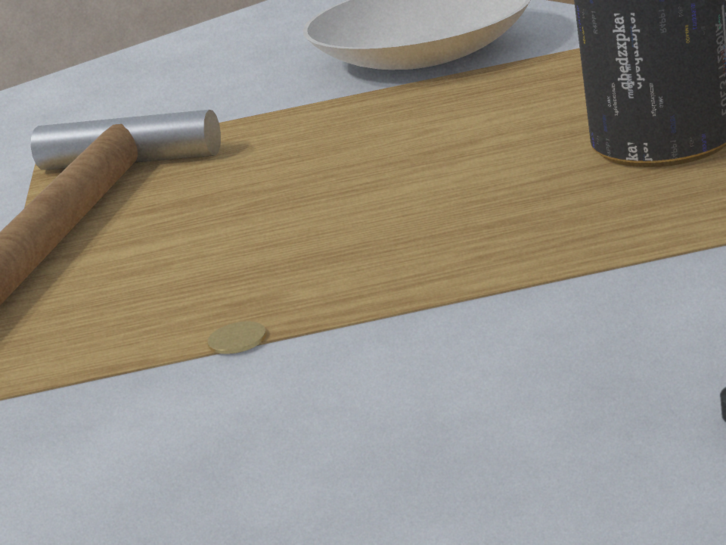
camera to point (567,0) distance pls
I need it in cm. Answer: About 338.6 centimetres.
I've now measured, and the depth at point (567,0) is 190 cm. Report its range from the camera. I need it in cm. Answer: 190 centimetres.
